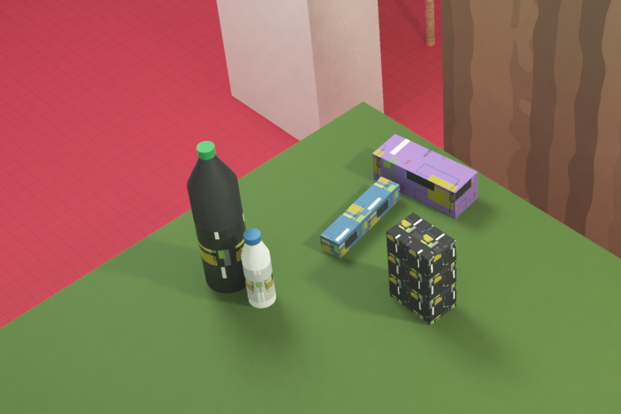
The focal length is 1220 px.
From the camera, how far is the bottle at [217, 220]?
I'd say 2.1 metres.

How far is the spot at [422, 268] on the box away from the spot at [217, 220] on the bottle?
Somewhere around 0.36 metres.

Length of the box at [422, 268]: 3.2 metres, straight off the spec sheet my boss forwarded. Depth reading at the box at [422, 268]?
Maybe 2.05 metres.

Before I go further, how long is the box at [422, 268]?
About 0.18 metres, going by the photo. Is 3.2 metres a typo?

